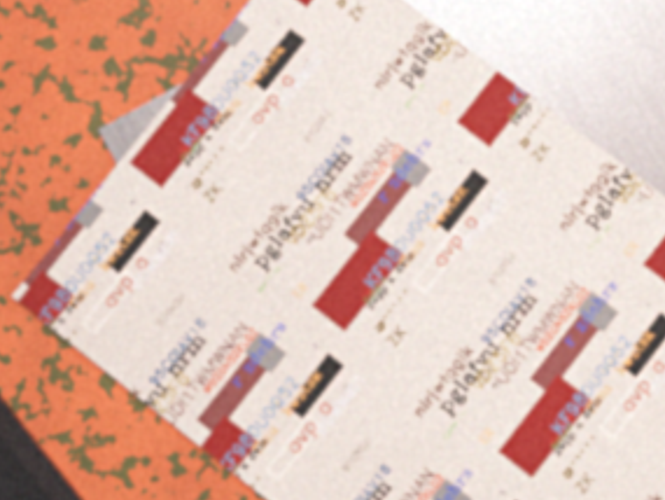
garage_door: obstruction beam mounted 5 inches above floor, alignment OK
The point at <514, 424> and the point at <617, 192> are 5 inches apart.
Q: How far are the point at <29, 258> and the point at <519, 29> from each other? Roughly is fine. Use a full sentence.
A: As the crow flies, the point at <29, 258> to the point at <519, 29> is 11 inches.
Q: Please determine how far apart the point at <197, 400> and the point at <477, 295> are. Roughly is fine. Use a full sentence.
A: Between the point at <197, 400> and the point at <477, 295>, the distance is 6 inches.
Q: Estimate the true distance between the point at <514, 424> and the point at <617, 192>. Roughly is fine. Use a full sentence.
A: The straight-line distance between the point at <514, 424> and the point at <617, 192> is 5 inches.
